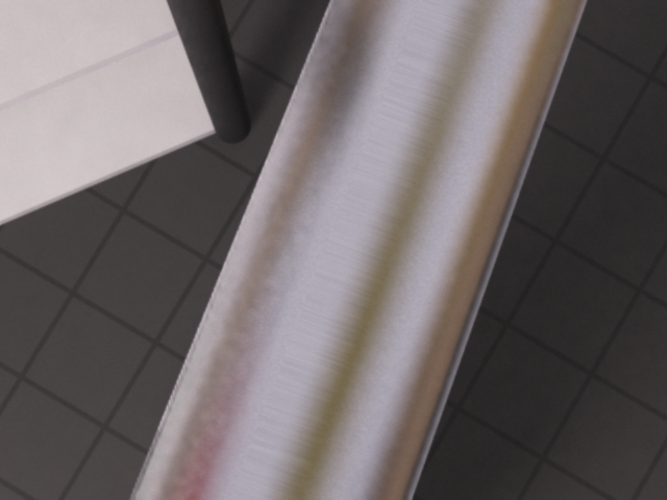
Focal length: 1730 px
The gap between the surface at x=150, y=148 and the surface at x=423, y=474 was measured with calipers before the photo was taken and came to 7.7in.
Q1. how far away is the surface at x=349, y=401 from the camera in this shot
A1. approximately 16.7in

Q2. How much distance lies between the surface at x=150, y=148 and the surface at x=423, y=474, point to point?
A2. 7.7in

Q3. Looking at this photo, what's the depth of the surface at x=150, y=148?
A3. approximately 31.4in

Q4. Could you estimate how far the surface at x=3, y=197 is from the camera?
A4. approximately 31.3in

